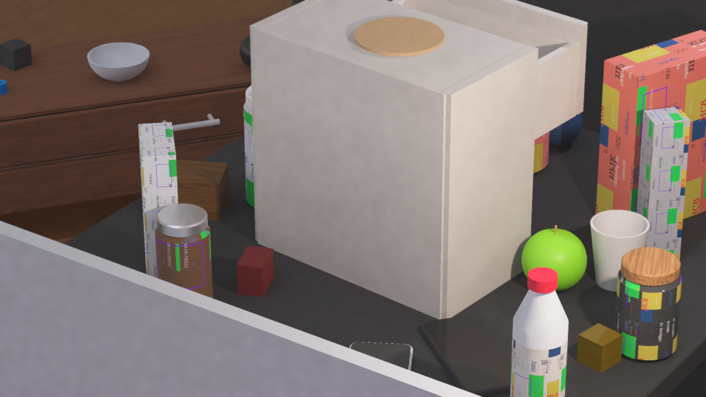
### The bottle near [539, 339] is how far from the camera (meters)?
2.21

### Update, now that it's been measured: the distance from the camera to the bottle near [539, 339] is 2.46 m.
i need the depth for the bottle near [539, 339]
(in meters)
2.46

